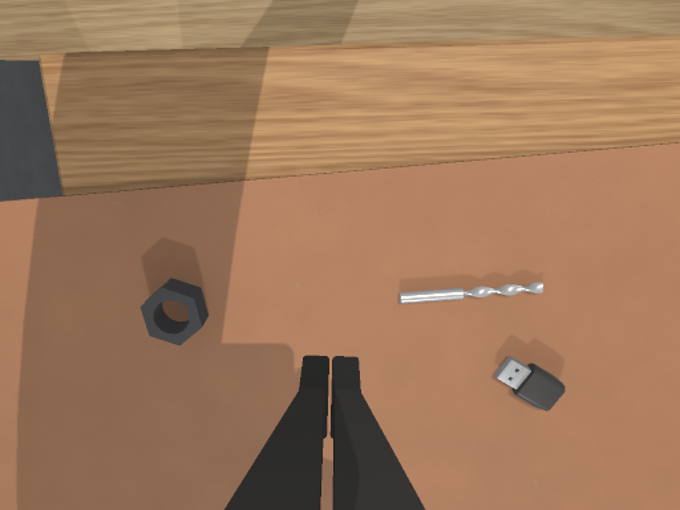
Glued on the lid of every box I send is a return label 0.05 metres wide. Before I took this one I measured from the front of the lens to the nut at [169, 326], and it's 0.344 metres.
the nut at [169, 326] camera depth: 0.344 metres
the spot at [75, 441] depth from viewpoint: 0.381 metres
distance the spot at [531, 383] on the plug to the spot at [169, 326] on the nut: 0.218 metres
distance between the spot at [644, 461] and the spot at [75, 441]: 0.372 metres
